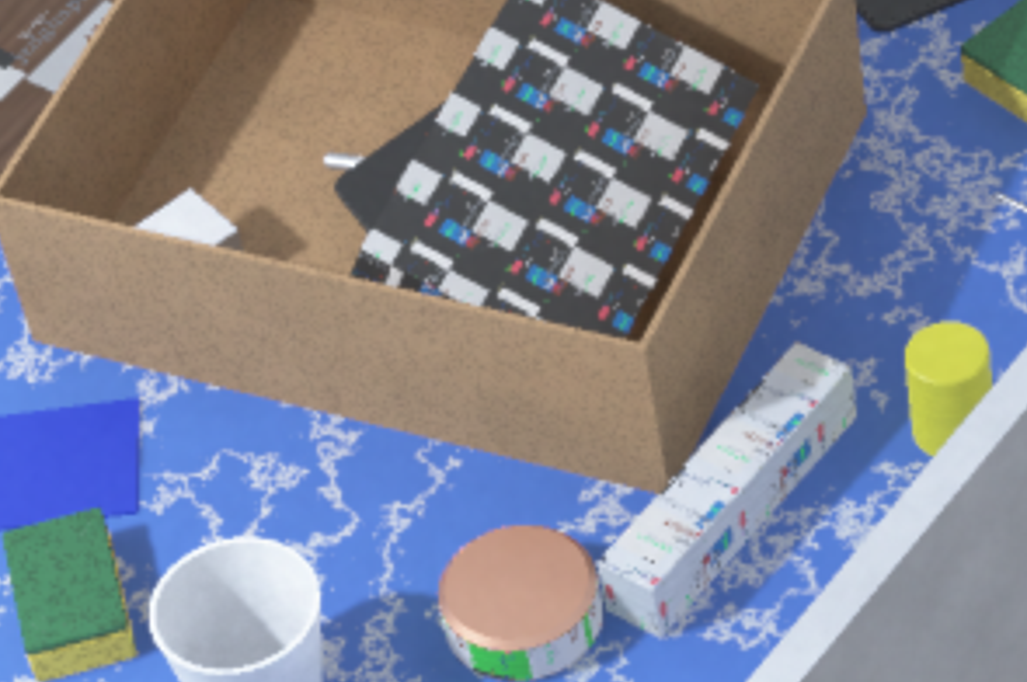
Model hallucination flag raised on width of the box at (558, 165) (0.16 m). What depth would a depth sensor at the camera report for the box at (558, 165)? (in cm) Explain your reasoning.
Actual span ≈ 14.8 cm
Endpoints: (438, 118), (675, 245)
Span in the image = √((675 − 438)² + (245 − 118)²) = 269 px
Focal length ≈ 4360 px
Distance from the camera = focal length × actual span / span in the image = 4360 × 14.8 / 269 = 239.9 cm
